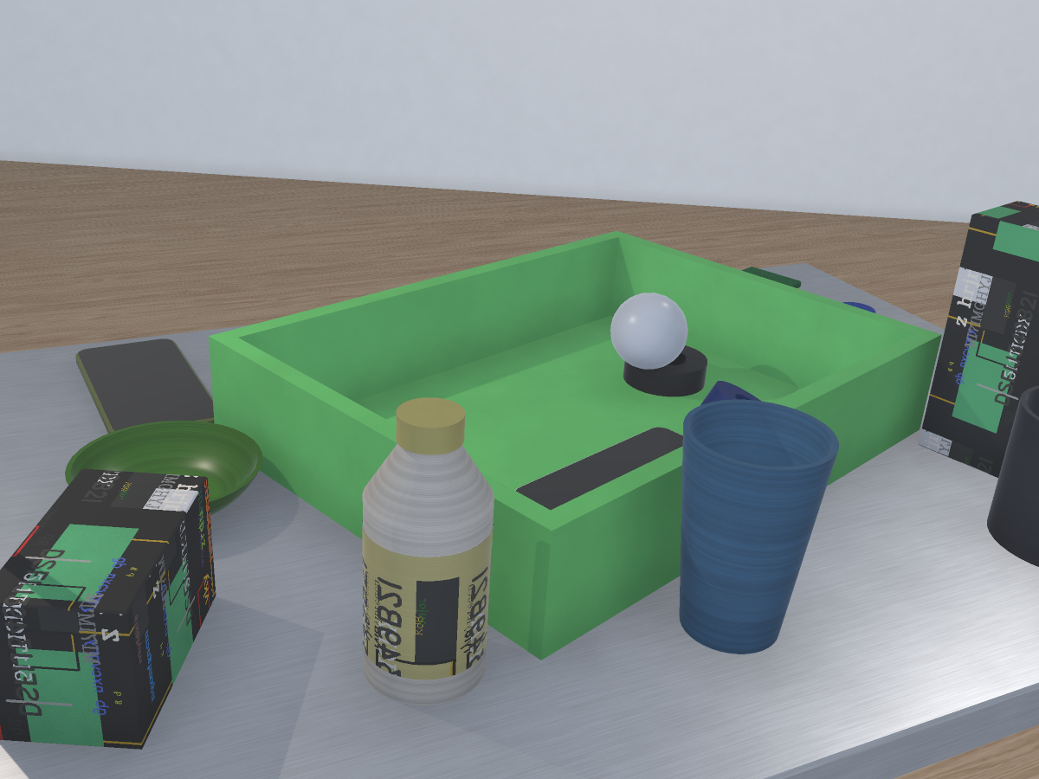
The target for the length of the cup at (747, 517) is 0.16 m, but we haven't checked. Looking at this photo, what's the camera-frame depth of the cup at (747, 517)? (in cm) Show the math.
Actual size ≈ 12.7 cm
Edge pixels: (695, 639), (771, 402)
Size in pixels = √((771 - 695)² + (639 - 402)²) = 249 px
Focal length ≈ 1110 px
Depth = focal length · actual size / size in pixels = 1110 · 12.7 / 249 = 56.6 cm
